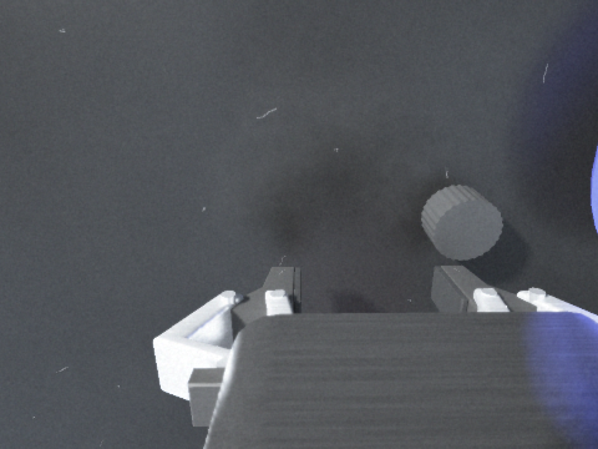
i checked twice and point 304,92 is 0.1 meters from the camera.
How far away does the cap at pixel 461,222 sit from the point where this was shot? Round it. around 0.11 meters
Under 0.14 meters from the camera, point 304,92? yes
